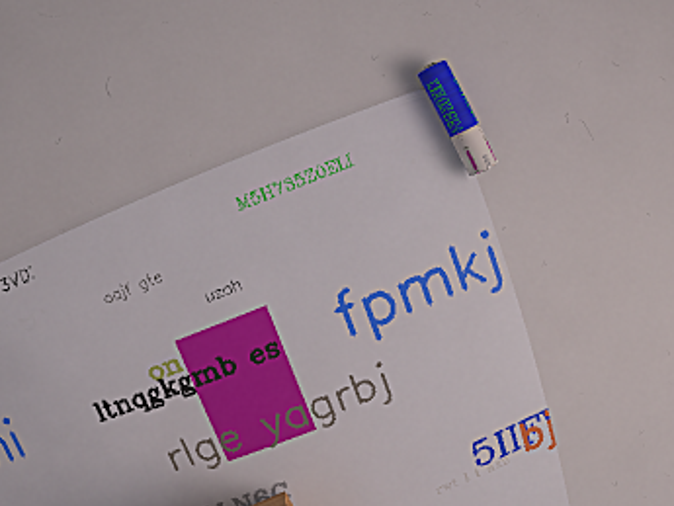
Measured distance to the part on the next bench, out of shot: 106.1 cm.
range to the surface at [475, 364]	27 cm
